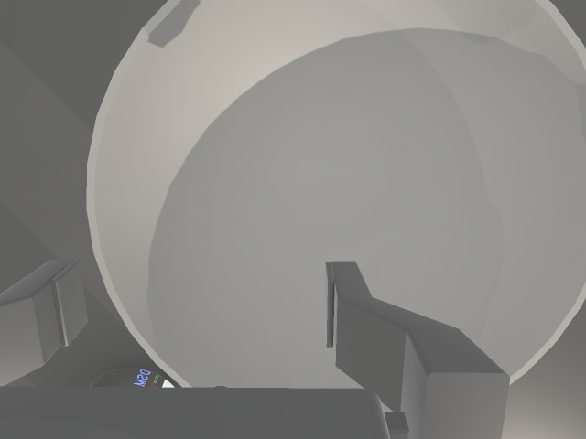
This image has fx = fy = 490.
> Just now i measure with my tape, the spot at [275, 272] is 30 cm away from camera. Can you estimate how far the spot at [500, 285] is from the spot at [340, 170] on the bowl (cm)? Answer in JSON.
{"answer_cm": 11}
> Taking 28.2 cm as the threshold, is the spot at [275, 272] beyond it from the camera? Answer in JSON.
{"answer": true}
